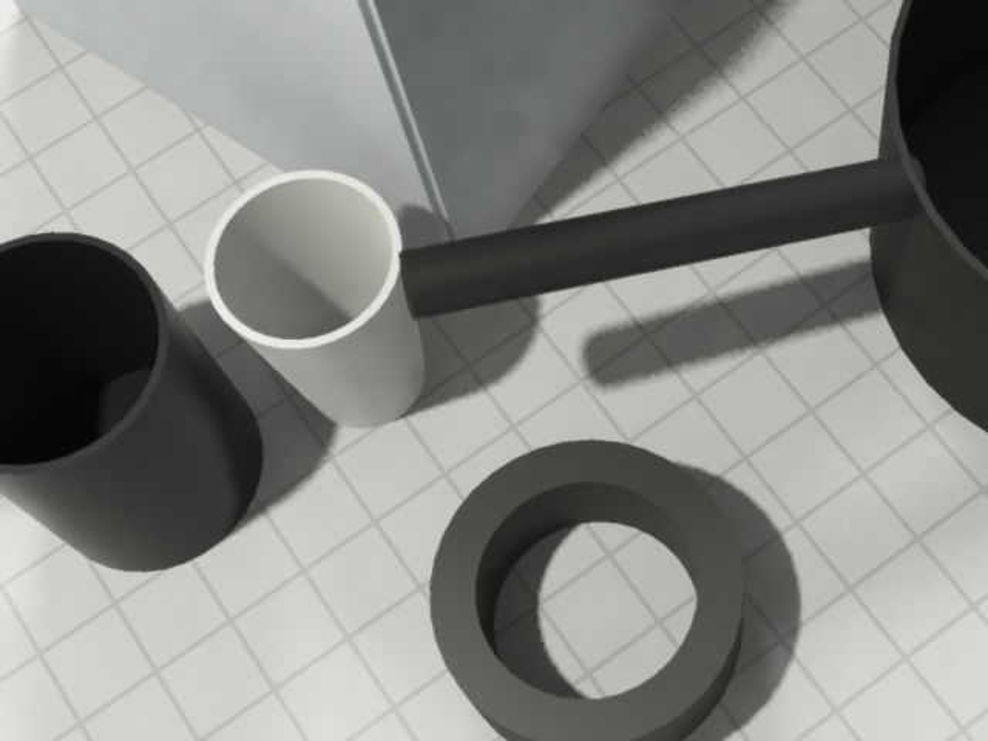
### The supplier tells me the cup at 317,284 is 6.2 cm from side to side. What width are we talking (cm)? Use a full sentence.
The cup at 317,284 measures 6.2 cm across.

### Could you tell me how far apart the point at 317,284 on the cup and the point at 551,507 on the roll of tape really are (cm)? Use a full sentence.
Taking depth into account, the point at 317,284 on the cup and the point at 551,507 on the roll of tape are 12.5 cm apart.

